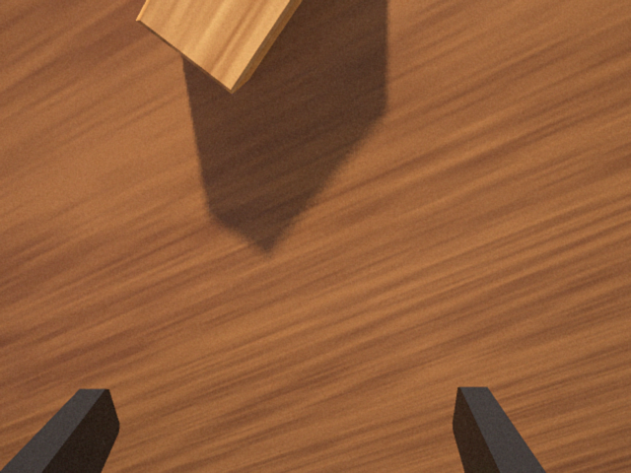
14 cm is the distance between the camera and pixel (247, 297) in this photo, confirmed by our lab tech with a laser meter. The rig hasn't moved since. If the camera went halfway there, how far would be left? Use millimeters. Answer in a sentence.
That would be 70 millimetres.
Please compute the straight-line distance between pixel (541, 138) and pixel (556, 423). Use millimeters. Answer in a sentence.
The direct distance between pixel (541, 138) and pixel (556, 423) works out to 120 millimetres.
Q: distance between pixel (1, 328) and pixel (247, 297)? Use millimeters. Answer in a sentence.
The Euclidean distance from pixel (1, 328) to pixel (247, 297) measures 87 millimetres.
